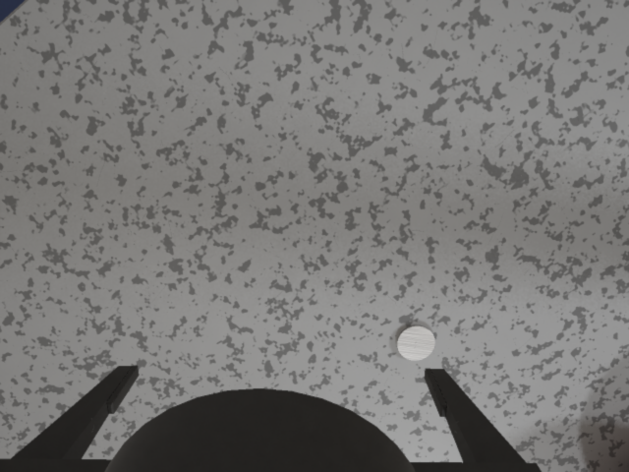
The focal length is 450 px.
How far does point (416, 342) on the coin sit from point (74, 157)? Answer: approximately 23.1 cm
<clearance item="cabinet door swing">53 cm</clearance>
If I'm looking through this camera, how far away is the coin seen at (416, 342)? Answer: approximately 28.6 cm
